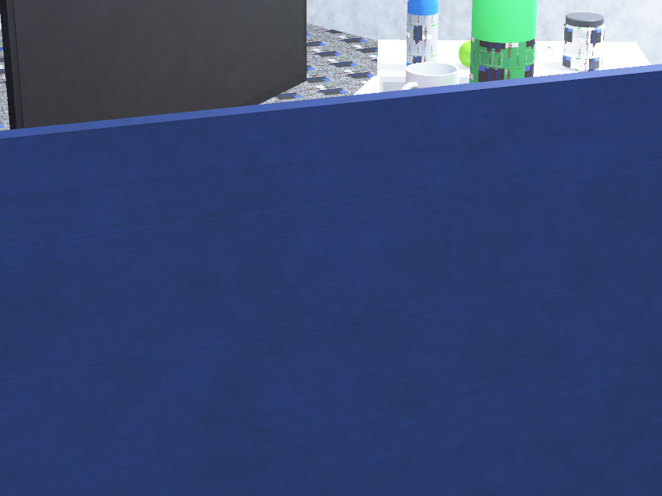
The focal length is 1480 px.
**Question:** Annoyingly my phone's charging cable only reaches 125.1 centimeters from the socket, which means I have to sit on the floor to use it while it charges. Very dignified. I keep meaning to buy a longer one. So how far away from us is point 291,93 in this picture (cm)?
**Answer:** Depth: 518.1 centimeters.

